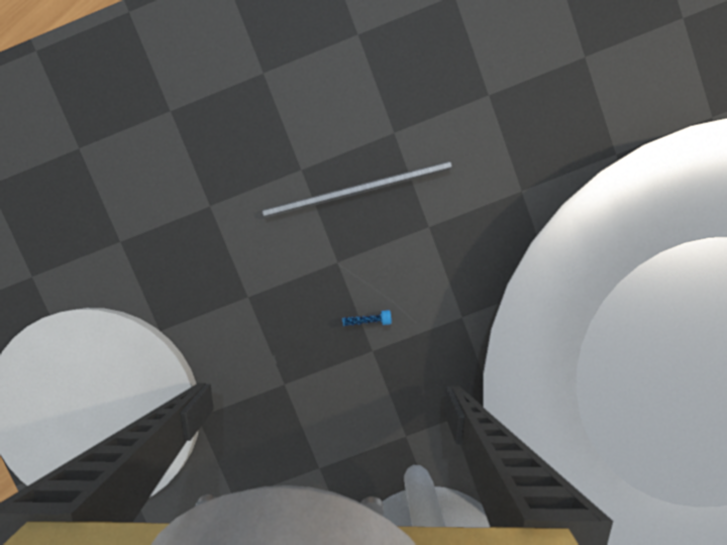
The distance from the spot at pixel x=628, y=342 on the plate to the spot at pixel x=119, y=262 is 9.1 inches.
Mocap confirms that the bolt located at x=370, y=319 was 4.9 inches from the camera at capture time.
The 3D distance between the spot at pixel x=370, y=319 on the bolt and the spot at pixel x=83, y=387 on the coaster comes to 5 inches.
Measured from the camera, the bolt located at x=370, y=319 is 4.9 inches away.
